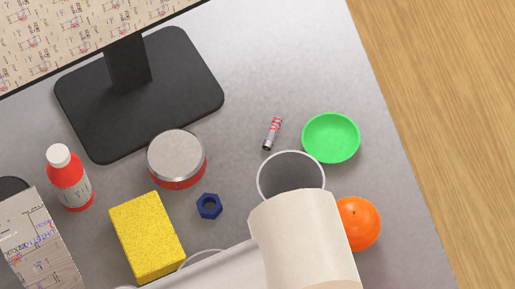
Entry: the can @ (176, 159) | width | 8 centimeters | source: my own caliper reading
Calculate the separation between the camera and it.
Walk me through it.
True size = 8.0 cm (given)
Edge pixels: (147, 168), (204, 149)
Size in pixels = sqrt((204 - 147)^2 + (168 - 149)^2) = 60 px
Focal length: about 1030 px
Distance from the camera = focal length * true size / size in pixels = 1030 * 8.0 / 60 = 137.3 cm
